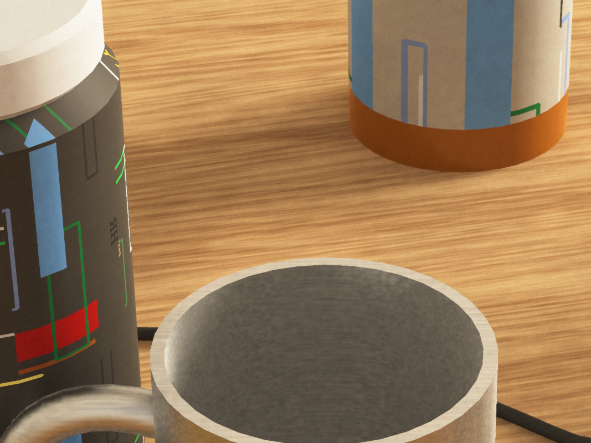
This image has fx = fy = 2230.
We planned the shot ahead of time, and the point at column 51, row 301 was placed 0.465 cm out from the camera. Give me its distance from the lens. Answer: About 0.465m, going by the photo. Is 0.465 cm a typo?
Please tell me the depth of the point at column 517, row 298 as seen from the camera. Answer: Around 0.625m
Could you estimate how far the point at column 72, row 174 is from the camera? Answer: Around 0.456m
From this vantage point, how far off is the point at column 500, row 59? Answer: Around 0.668m
